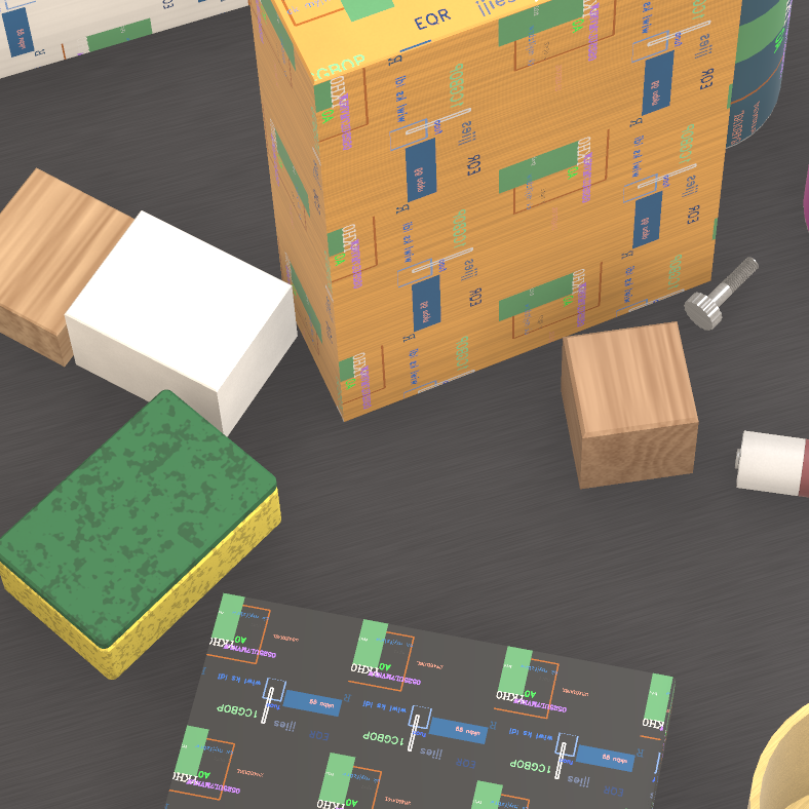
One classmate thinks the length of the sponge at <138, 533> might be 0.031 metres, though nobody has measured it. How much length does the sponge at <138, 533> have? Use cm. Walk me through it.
Distance ≈ 112.9 cm
Opposite edges: (43, 622), (232, 441)
Apparent size = √((232 − 43)² + (622 − 441)²) = 262 px
Focal length ≈ 3190 px
True size = distance × apparent size ÷ focal length = 112.9 × 262 ÷ 3190 = 9.3 cm
